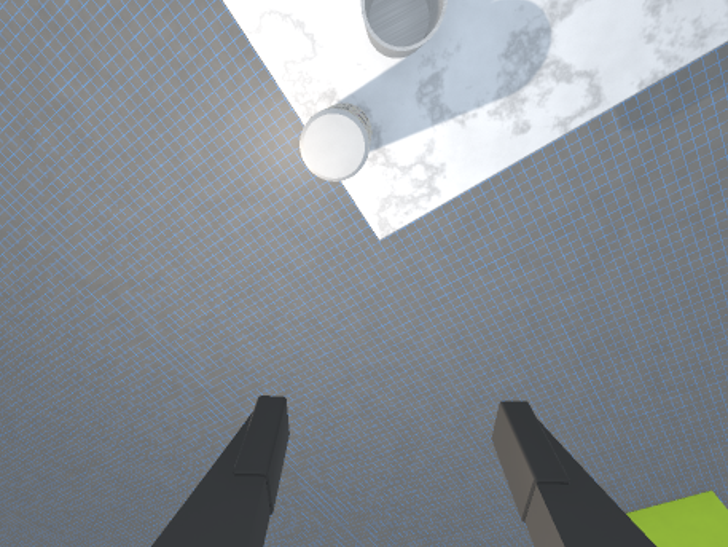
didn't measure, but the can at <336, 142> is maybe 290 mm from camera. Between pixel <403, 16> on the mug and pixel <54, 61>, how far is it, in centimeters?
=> 108.6
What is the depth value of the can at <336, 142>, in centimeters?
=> 35.6
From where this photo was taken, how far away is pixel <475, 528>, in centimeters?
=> 179.7
